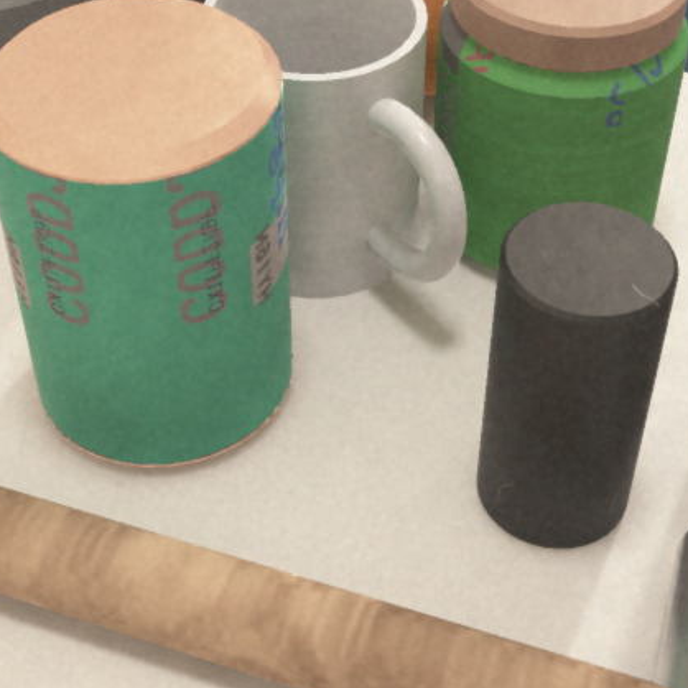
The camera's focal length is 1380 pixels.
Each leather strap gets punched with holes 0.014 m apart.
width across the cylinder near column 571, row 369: 0.039 m
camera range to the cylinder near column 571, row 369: 0.314 m
